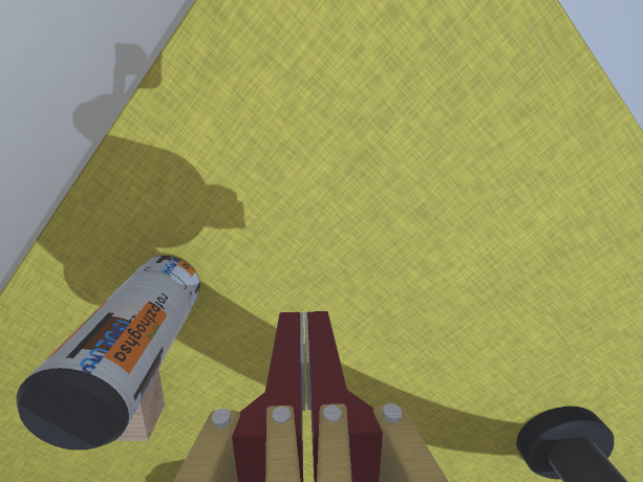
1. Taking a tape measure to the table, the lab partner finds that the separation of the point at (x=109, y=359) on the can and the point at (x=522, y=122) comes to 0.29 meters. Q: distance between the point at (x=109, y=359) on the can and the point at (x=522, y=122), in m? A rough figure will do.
0.29
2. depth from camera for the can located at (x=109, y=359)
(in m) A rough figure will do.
0.15
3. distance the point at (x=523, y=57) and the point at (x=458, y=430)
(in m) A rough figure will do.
0.34
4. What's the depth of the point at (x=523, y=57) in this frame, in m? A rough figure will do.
0.21
